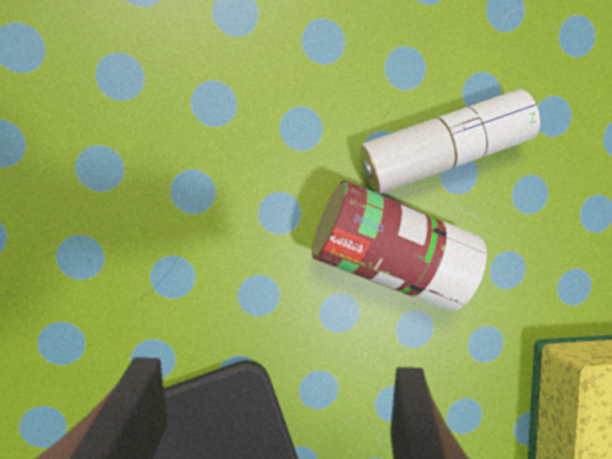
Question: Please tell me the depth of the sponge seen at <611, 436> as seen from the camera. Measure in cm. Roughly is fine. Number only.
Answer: 21

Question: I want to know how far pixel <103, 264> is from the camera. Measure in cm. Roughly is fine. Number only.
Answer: 21

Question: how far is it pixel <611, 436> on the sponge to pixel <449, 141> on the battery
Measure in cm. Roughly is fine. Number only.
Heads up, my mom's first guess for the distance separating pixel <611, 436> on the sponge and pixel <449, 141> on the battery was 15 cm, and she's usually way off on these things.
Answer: 14

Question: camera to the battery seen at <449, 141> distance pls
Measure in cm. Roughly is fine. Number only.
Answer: 20

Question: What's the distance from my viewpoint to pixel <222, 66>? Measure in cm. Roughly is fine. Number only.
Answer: 21

